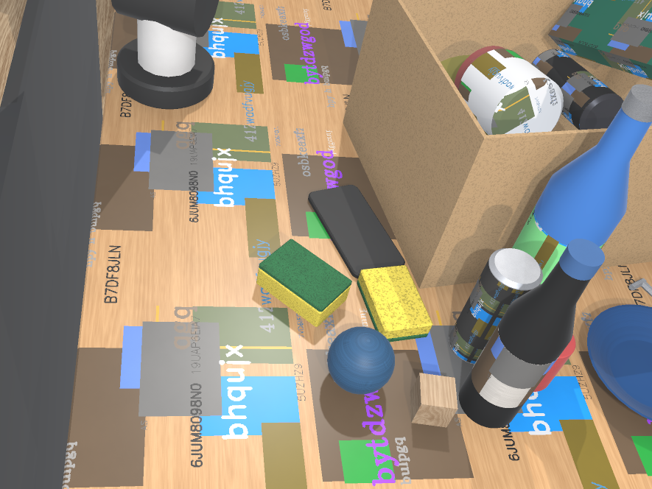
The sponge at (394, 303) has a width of 6 cm.
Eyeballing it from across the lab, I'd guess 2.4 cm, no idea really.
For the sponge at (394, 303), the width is 6 cm.
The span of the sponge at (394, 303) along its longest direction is 8.8 cm.
